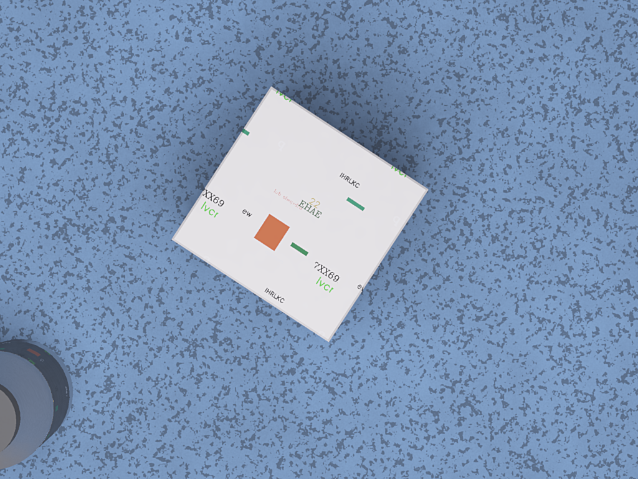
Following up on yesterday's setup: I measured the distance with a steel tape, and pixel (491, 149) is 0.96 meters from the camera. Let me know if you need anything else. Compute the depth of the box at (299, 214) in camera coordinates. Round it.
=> 0.85 meters.
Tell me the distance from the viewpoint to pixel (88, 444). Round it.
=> 0.96 meters.
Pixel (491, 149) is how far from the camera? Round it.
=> 0.96 meters.
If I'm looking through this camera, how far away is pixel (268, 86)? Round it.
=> 0.96 meters.
